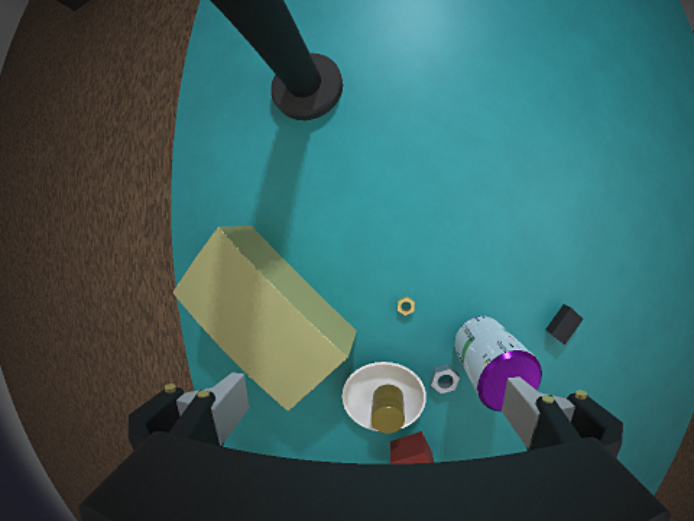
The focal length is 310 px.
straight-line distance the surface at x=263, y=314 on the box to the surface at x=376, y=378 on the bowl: 6.8 inches
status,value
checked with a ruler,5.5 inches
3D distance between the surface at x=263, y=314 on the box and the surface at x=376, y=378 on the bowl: 5.5 inches
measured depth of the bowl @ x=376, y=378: 12.2 inches
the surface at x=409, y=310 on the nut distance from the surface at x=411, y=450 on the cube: 6.2 inches
